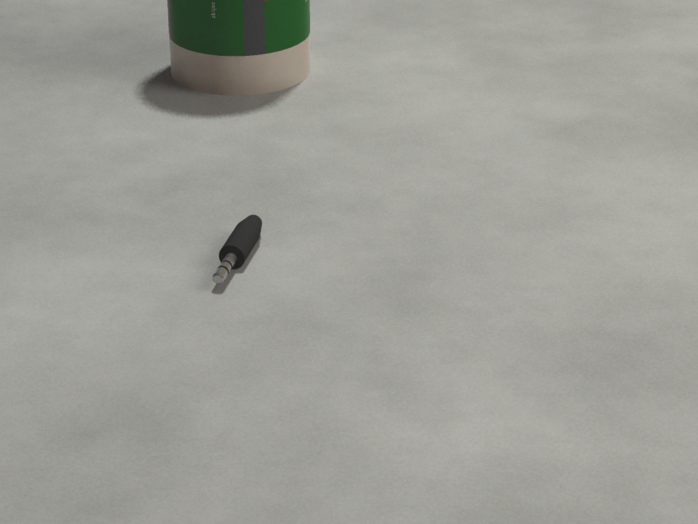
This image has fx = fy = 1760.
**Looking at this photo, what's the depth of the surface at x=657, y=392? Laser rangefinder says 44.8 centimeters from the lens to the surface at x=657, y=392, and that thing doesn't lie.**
44.8 centimeters.

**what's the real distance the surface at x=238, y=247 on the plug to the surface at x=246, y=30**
13.7 centimeters.

